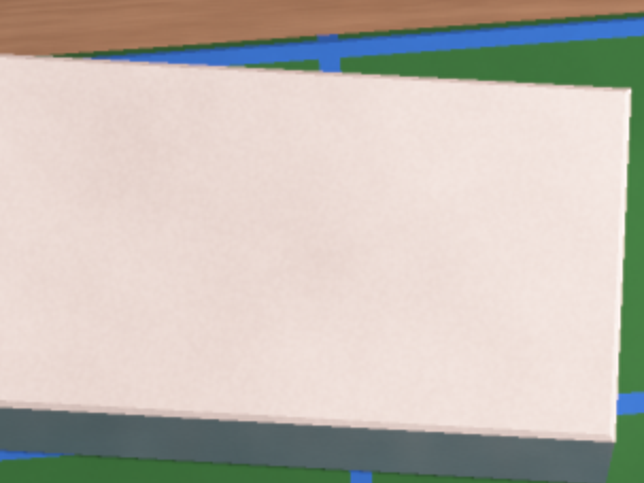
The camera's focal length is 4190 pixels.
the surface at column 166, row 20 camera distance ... 1.51 m.
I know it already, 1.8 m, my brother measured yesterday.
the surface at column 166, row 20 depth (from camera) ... 1.8 m.
